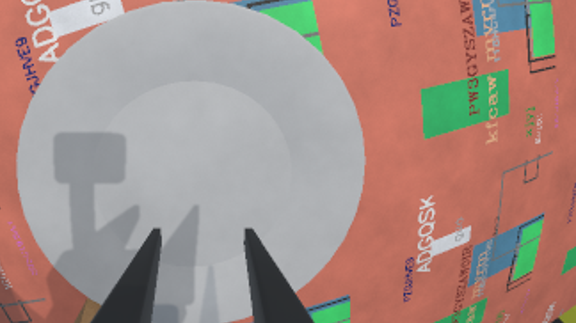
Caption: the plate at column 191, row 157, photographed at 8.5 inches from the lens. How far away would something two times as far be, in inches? 17 inches.
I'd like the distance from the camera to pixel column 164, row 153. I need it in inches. 8.3 inches.
